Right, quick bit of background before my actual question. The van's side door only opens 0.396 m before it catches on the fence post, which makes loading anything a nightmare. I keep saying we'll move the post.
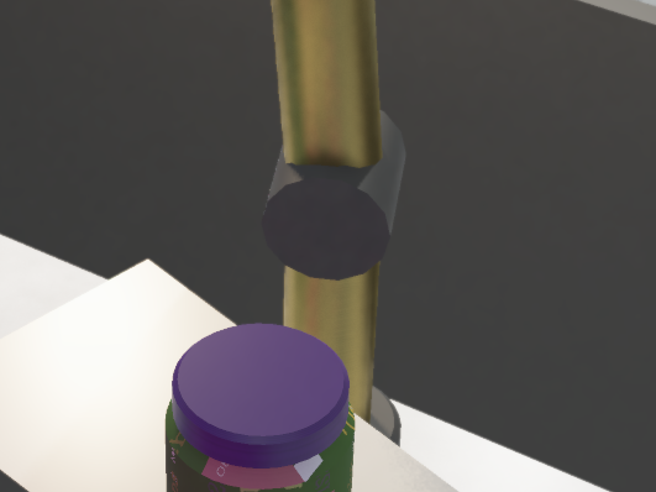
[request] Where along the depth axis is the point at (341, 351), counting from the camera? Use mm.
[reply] 1073
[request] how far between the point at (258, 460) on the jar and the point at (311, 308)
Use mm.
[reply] 361
